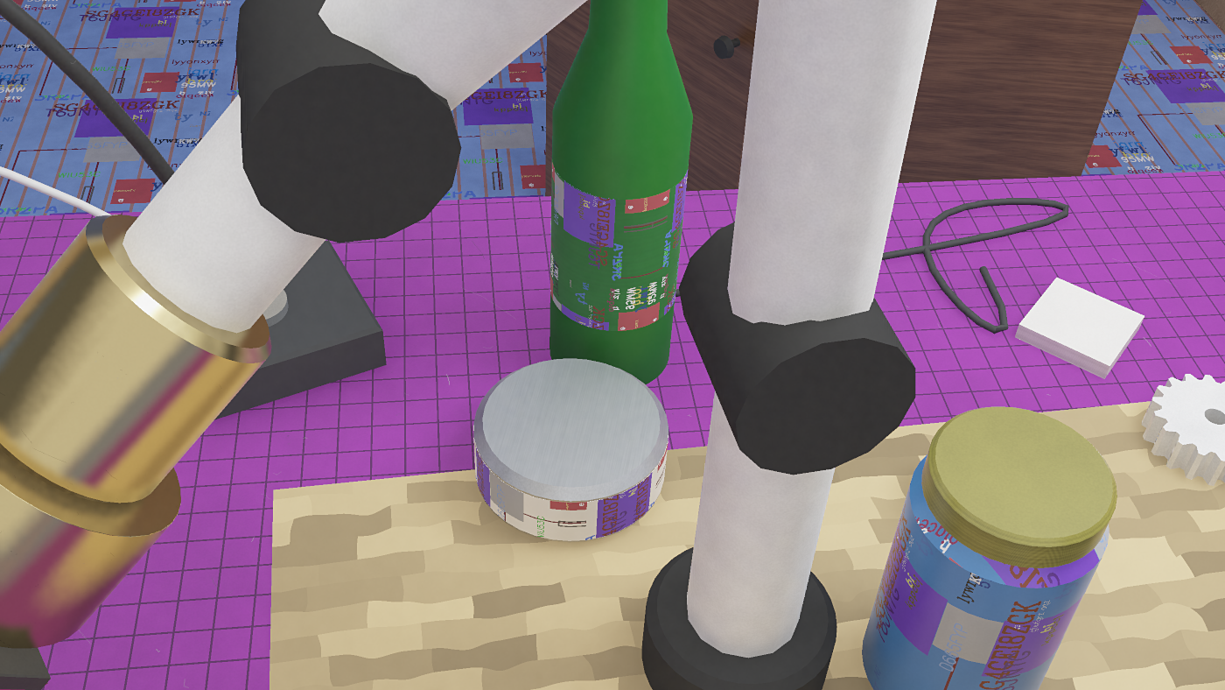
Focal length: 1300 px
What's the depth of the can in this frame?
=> 55 centimetres
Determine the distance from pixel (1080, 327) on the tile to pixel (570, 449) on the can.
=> 28.5 centimetres
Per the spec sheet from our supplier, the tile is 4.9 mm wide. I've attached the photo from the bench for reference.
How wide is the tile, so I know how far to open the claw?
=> That 4.9 mm doesn't fit this picture. I'd estimate 4.9 centimetres.
